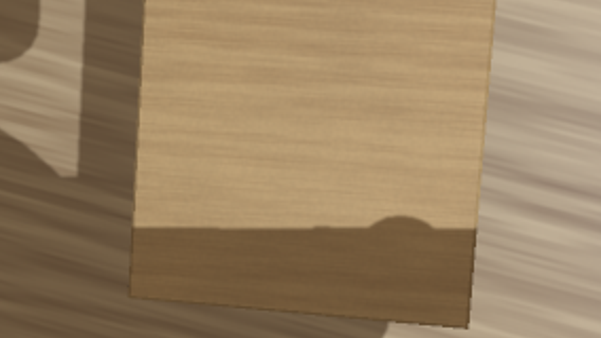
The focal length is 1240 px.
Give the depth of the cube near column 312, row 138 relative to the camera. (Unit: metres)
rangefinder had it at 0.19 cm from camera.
That 0.19 cm doesn't fit this picture. I'd estimate 0.186 m.
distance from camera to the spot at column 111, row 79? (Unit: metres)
~0.242 m.
